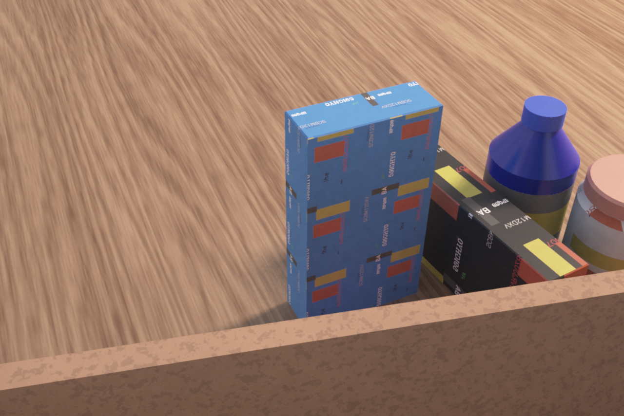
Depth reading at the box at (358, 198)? Close to 19.2 inches.
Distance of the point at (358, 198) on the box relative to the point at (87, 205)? Estimated: 11.3 inches.
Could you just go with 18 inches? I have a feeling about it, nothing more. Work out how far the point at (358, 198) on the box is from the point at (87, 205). Around 11.3 inches, point to point.
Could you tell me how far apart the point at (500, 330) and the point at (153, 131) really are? Around 19.7 inches, point to point.
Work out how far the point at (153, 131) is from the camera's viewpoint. Roughly 29.6 inches.
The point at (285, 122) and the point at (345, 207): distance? About 2.7 inches apart.
